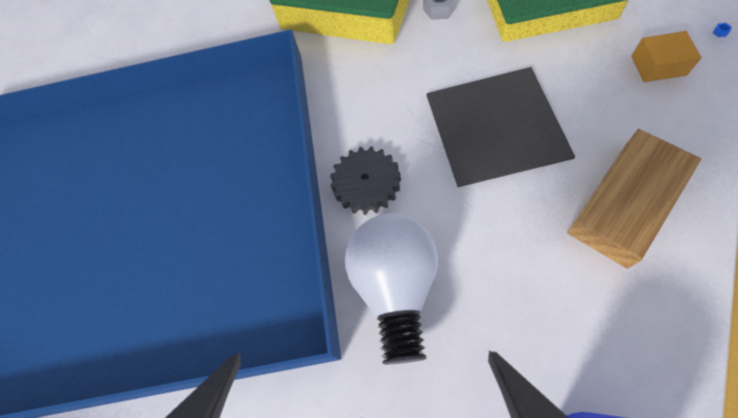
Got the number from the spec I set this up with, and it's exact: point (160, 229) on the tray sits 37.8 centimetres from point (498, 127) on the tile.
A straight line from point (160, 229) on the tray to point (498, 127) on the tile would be 37.8 centimetres long.
